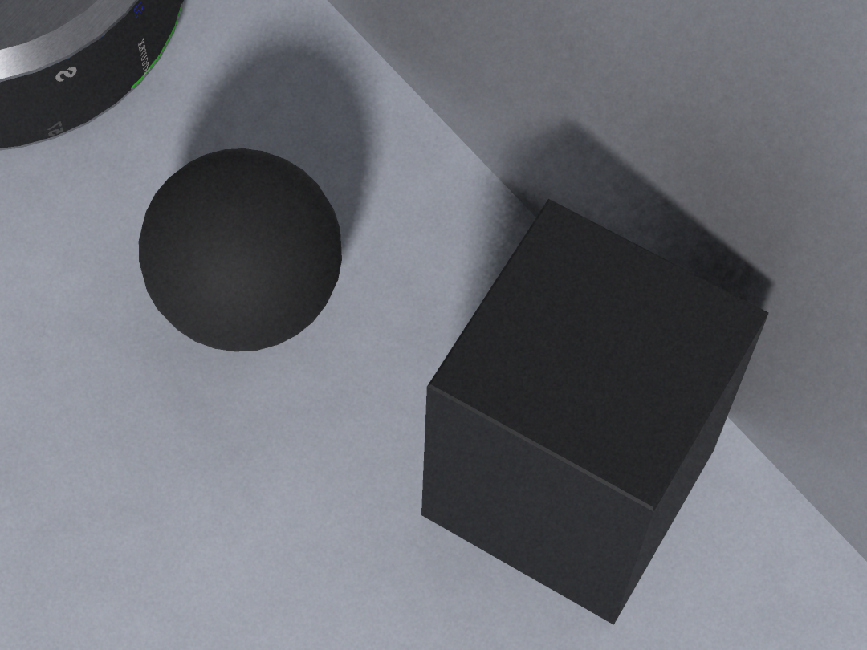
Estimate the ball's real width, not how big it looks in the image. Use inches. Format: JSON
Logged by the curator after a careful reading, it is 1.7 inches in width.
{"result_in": 1.7}
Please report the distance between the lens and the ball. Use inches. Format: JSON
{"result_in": 16.3}
